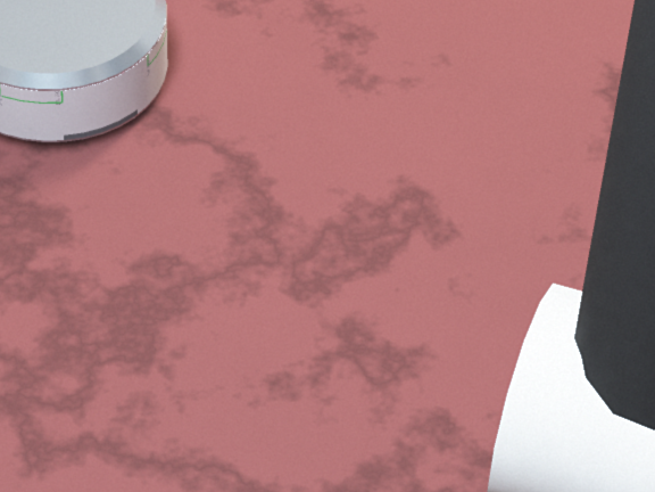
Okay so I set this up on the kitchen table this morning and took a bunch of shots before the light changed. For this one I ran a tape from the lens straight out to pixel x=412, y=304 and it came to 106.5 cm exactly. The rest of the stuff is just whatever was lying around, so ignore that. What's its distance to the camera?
106.5 cm
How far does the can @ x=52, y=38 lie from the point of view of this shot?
110.4 cm
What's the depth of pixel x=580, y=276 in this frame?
107.7 cm
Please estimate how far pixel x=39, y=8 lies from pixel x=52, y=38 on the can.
1.7 cm
